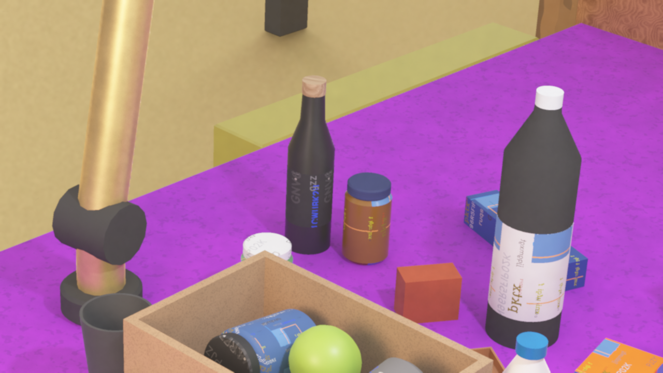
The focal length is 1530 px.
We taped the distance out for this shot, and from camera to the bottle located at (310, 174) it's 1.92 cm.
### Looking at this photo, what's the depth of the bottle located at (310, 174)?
About 1.92 metres, going by the photo. Is 1.92 cm a typo?

